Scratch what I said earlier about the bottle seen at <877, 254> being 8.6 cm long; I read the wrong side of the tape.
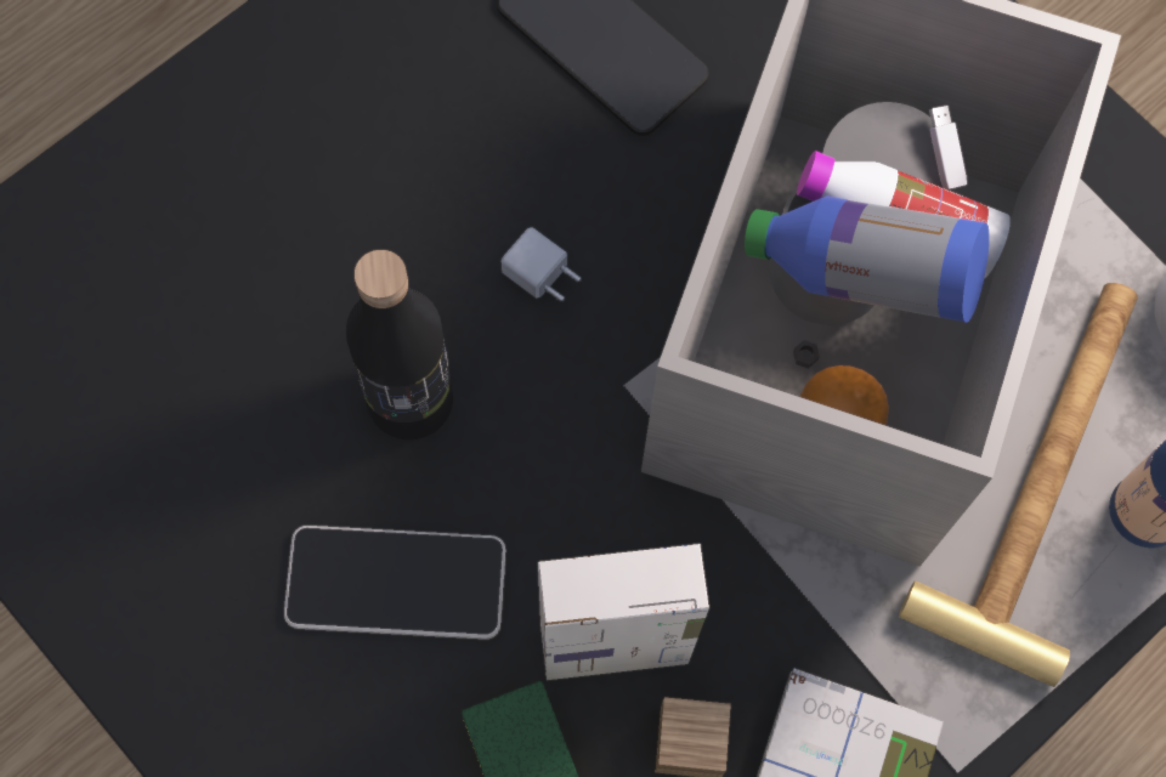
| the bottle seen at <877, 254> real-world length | 14.8 cm |
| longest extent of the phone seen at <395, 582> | 14.3 cm |
